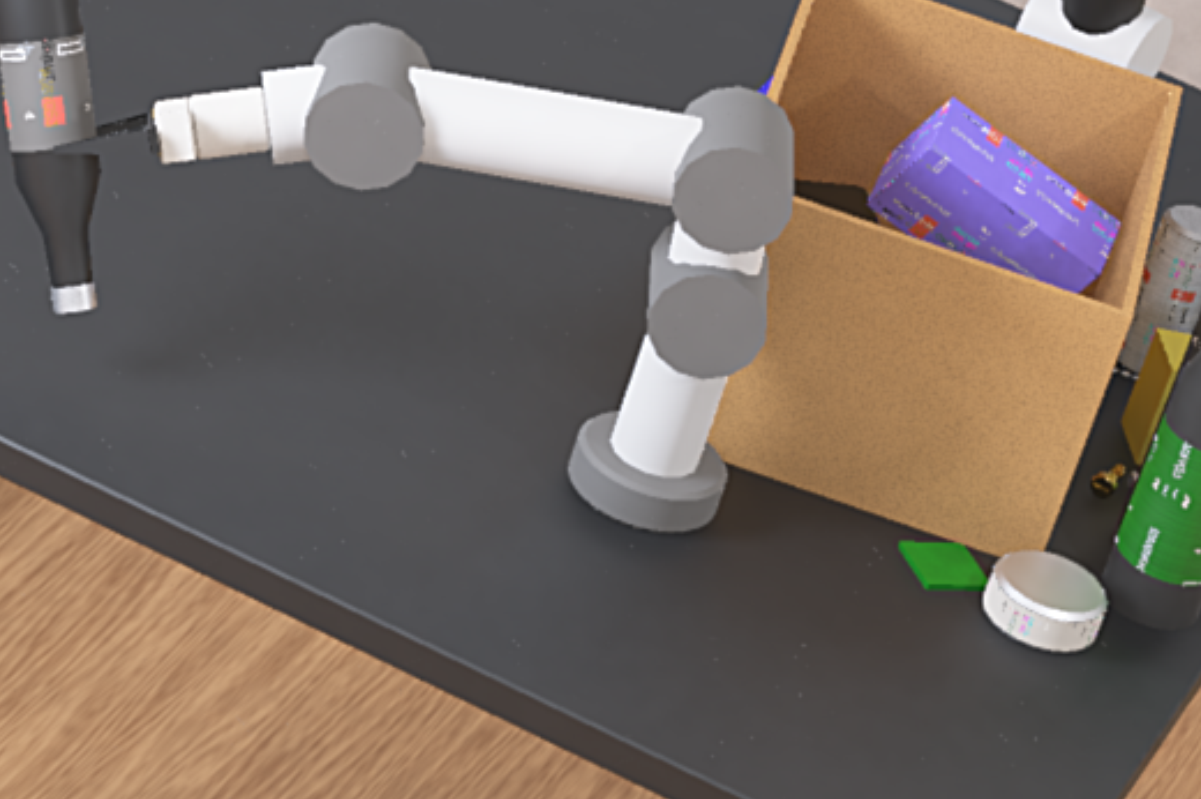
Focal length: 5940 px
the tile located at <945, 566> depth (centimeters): 429
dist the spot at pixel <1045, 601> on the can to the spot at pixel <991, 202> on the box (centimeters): 37
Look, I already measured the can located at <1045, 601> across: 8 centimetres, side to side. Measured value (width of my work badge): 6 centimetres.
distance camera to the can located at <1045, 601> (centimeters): 412
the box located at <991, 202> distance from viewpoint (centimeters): 435
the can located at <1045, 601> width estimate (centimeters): 8
